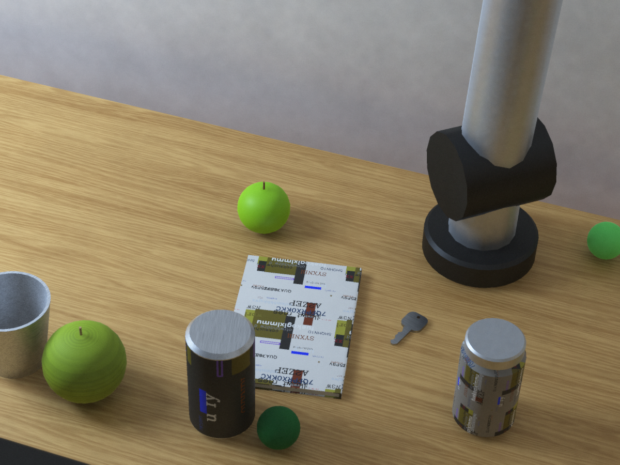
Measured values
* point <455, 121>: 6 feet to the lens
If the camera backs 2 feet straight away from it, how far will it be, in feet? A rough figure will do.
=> Going by the figure you gave, it's 8 feet.
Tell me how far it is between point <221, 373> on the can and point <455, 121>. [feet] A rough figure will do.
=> 2 feet
